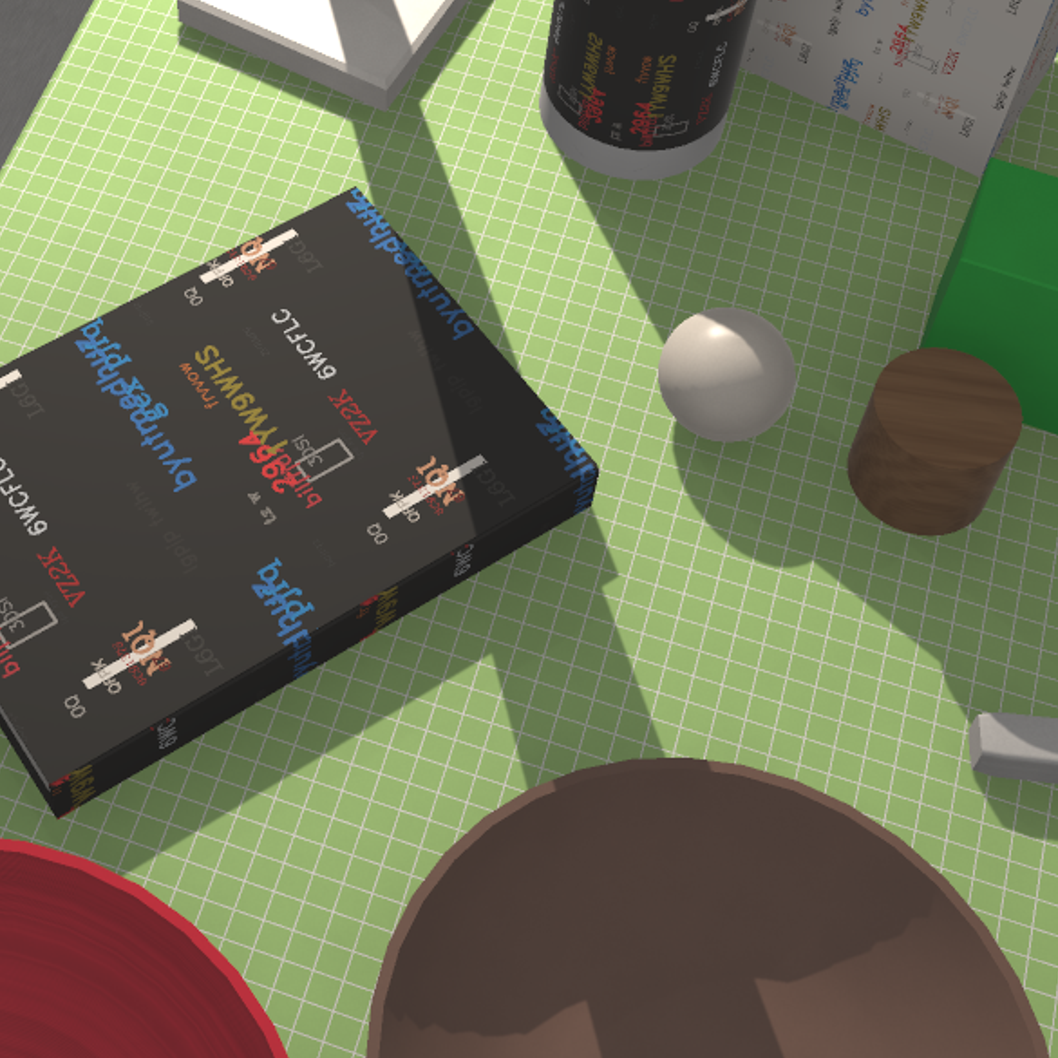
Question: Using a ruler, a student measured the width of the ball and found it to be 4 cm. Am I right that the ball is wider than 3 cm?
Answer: Yes.

